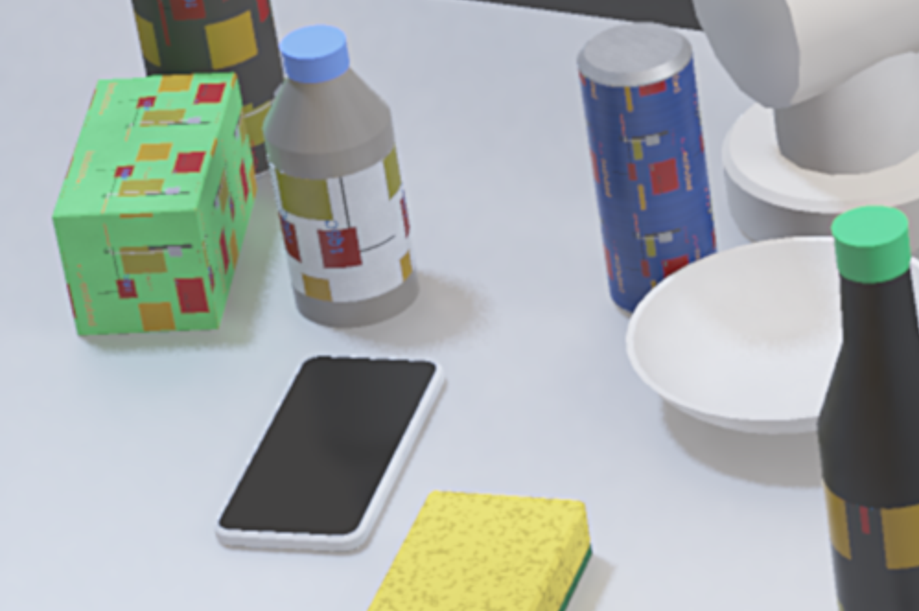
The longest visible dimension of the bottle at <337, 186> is 0.15m.
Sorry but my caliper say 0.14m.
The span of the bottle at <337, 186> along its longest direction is 0.14m.
